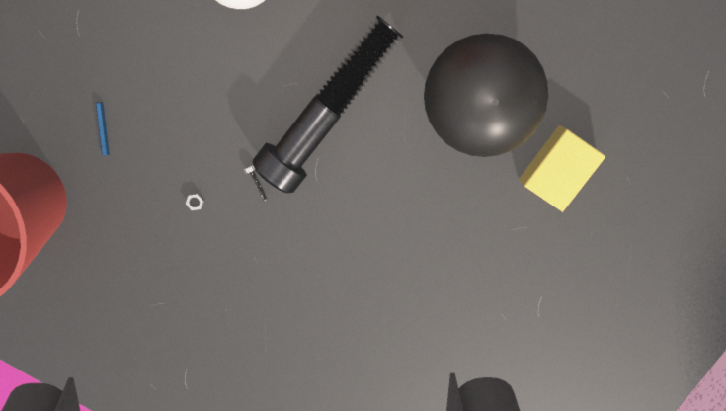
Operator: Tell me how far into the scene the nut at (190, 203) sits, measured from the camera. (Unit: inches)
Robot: 17.8 inches
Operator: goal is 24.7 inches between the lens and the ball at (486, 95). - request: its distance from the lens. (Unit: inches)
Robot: 14.7 inches
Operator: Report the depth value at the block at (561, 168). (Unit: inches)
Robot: 16.9 inches
